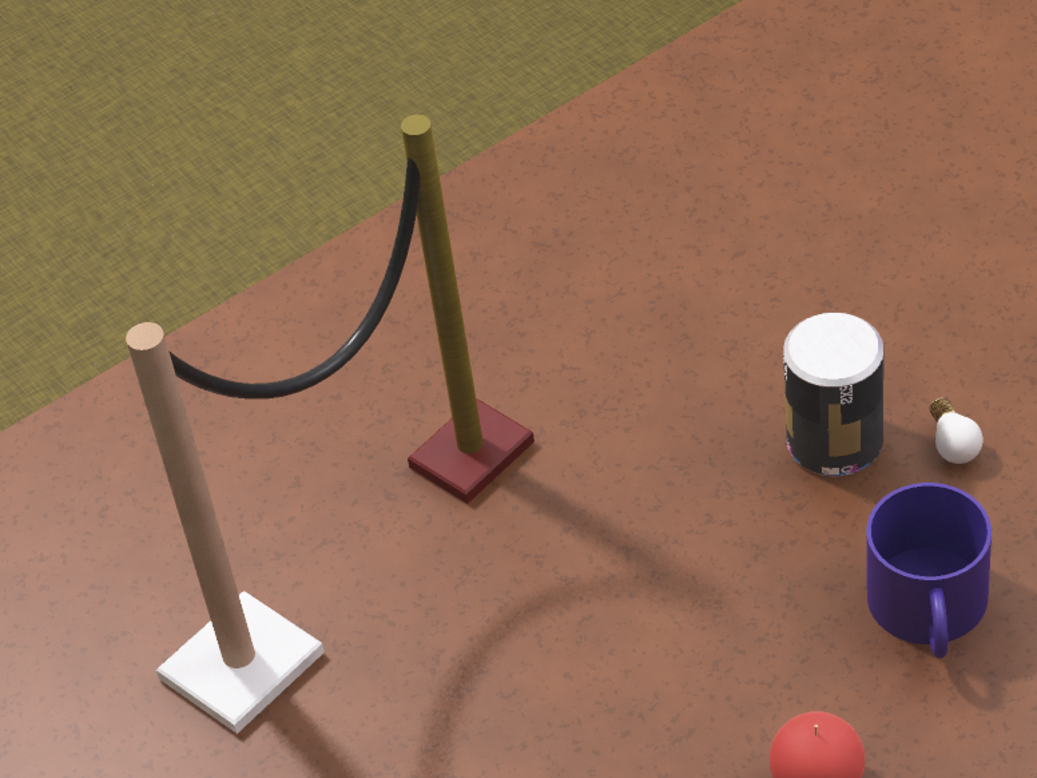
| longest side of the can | 0.4 ft |
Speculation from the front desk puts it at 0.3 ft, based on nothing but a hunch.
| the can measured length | 0.4 ft |
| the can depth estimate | 6.7 ft |
